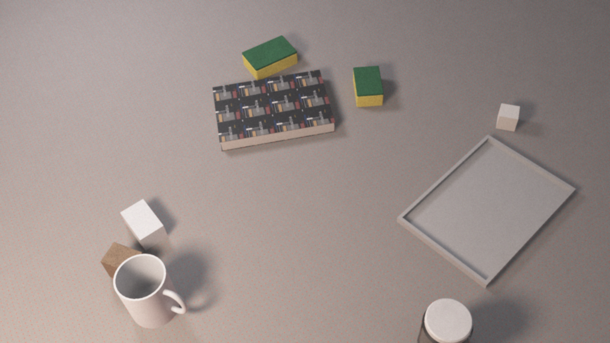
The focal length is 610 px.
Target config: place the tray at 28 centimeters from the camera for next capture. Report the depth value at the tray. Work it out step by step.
Physical span ≈ 21.1 cm
Endpoints: (448, 170), (527, 243)
Span in pixels = sqrt((527 - 448)^2 + (243 - 170)^2) = 108 px
Depth = focal length * physical span / span in pixels = 610 * 21.1 / 108 = 119.2 cm
